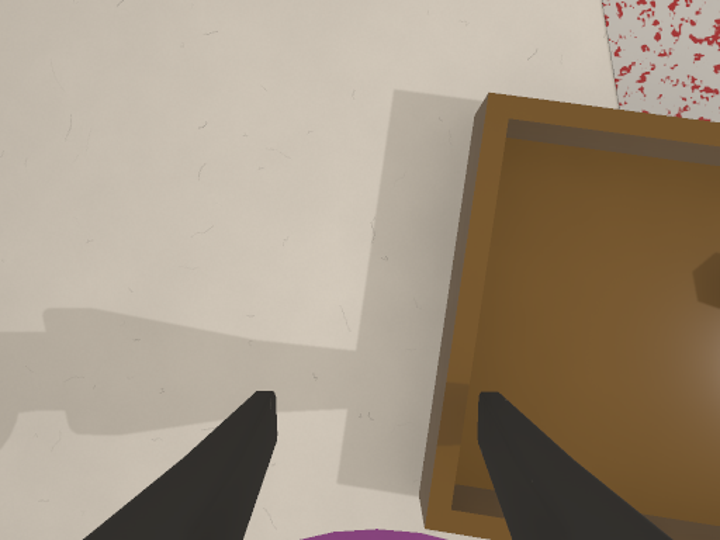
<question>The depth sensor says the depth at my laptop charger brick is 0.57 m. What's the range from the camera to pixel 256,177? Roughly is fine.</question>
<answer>0.17 m</answer>
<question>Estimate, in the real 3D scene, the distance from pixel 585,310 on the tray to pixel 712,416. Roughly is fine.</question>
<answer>0.05 m</answer>
